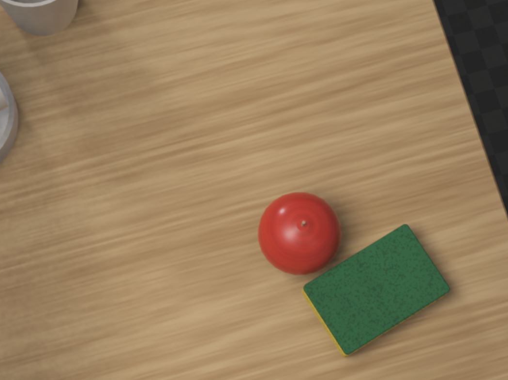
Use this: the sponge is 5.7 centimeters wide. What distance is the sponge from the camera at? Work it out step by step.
Physical size ≈ 5.7 cm, as given
Endpoints: (353, 255), (397, 325)
Size in the image = √((397 − 353)² + (325 − 255)²) = 83 px
Focal length ≈ 1330 px
Distance from the camera = focal length × physical size ÷ size in the image = 1330 × 5.7 ÷ 83 = 91.3 cm
